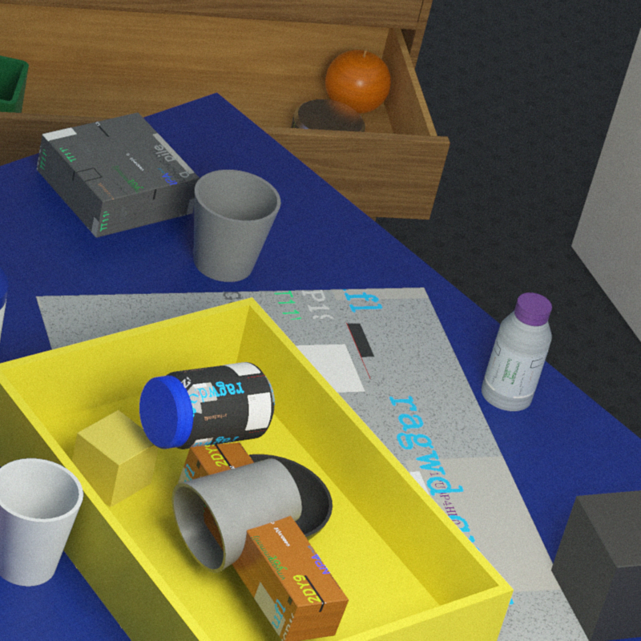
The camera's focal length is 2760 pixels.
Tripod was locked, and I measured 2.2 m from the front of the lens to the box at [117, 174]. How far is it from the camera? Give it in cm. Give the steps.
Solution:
Depth ≈ 220.0 cm (your figure)
So the depth is 220.0 cm.
